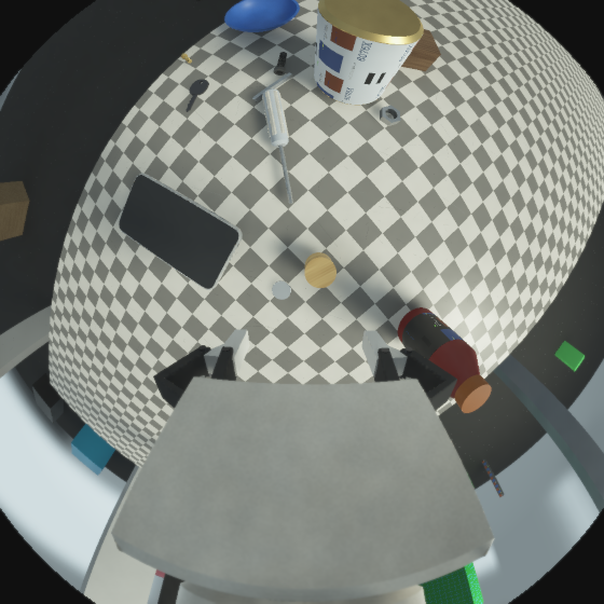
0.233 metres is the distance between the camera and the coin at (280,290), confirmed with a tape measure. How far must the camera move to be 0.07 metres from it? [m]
0.163 metres
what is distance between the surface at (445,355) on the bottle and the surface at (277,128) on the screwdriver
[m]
0.245 metres
